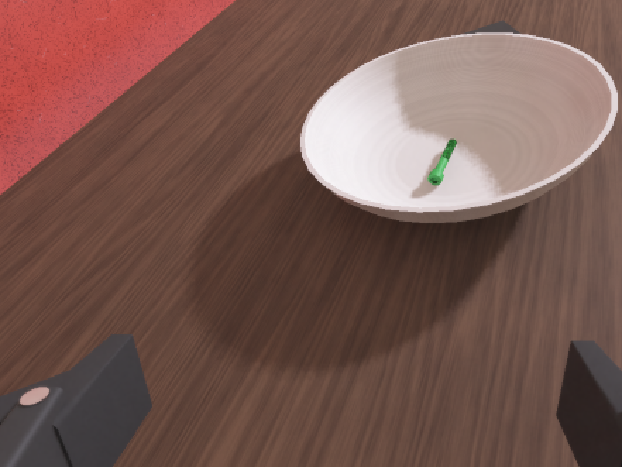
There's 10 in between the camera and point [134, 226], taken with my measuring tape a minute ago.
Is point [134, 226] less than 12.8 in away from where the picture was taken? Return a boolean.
true
